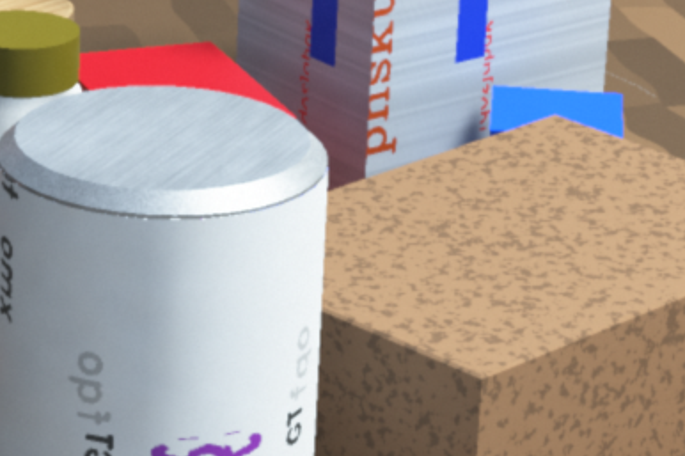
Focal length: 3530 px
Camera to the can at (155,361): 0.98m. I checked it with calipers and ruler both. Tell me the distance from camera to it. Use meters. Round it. 0.98m
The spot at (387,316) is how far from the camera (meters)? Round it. 1.1m
